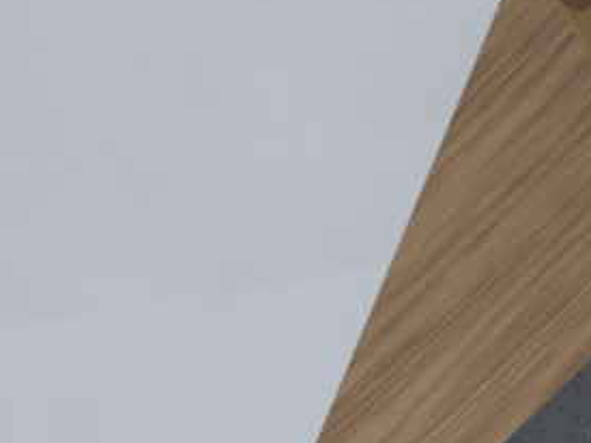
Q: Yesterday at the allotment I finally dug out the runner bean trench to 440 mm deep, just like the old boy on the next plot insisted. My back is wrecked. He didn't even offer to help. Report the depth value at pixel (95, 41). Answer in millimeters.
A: around 98 mm
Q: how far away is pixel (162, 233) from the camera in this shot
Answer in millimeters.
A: around 108 mm
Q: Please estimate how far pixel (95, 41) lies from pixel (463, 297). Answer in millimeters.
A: around 87 mm
